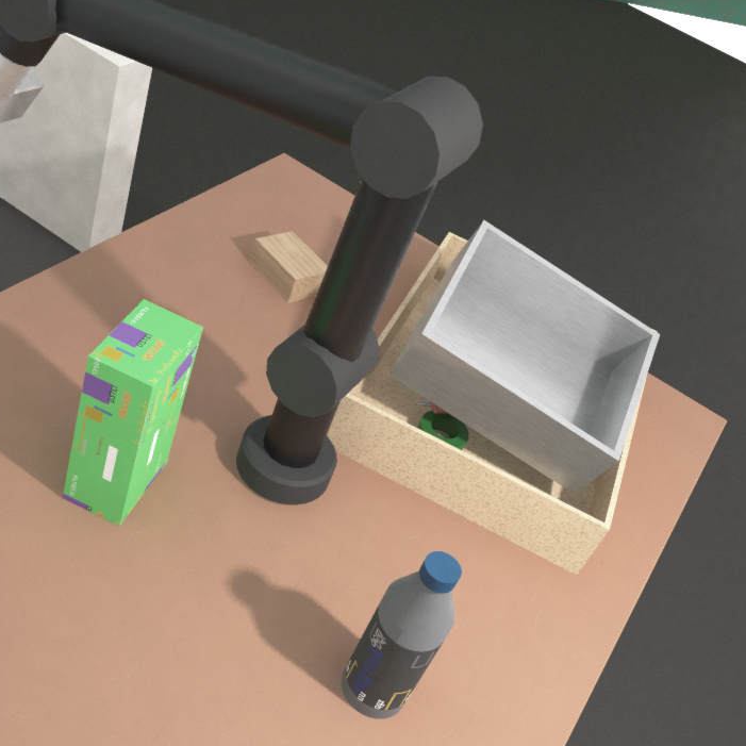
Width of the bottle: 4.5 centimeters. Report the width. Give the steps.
Physical size = 4.5 cm (as stated)
No estimate is needed, so the answer is 4.5 cm.
